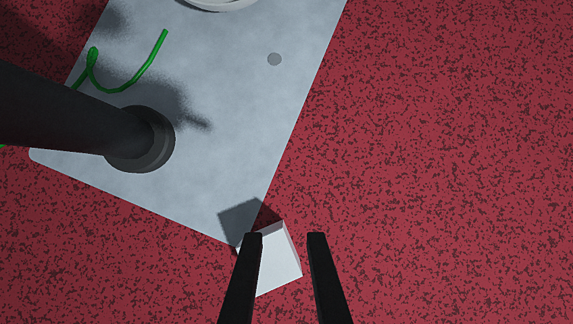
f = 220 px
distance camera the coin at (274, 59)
about 314 mm
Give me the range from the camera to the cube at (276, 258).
about 235 mm
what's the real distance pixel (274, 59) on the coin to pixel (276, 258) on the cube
about 261 mm
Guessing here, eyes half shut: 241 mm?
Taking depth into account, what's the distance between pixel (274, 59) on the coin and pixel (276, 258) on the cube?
about 261 mm
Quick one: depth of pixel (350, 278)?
about 287 mm
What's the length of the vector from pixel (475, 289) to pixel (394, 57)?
about 329 mm
